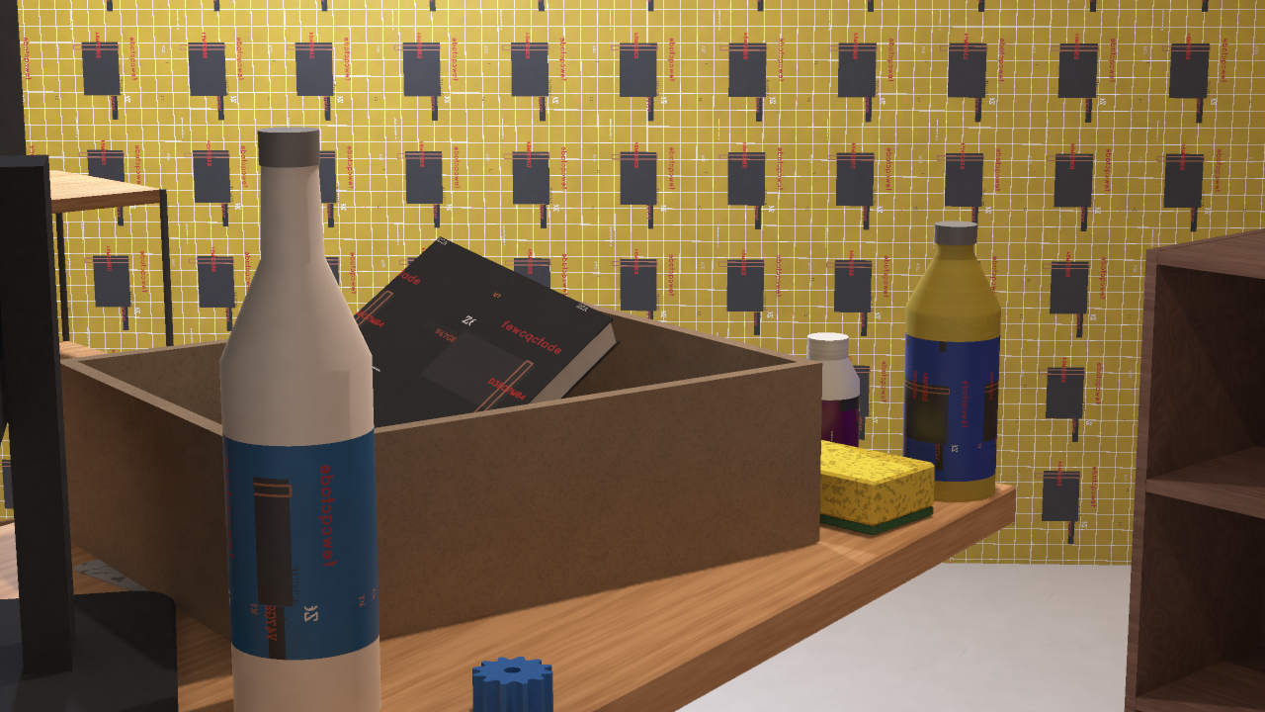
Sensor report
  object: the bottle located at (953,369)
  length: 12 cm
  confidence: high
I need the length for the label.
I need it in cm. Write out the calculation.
Physical size ≈ 12.0 cm (given)
There's nothing to calculate: the length is 12.0 cm.
